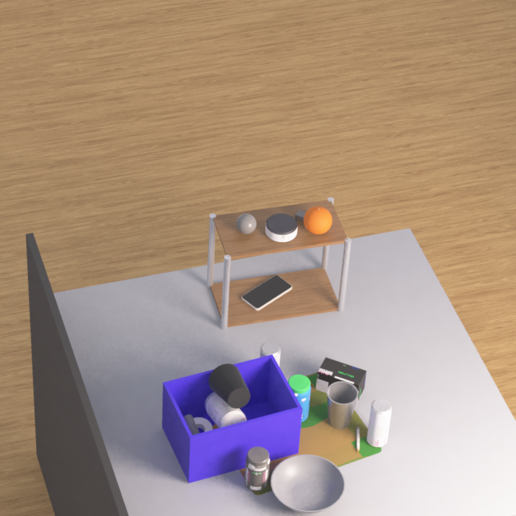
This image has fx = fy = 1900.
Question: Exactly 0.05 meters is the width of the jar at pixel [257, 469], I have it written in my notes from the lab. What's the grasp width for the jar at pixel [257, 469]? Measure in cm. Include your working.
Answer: Real size = 5.0 cm (your figure)
So the width is 5.0 cm.
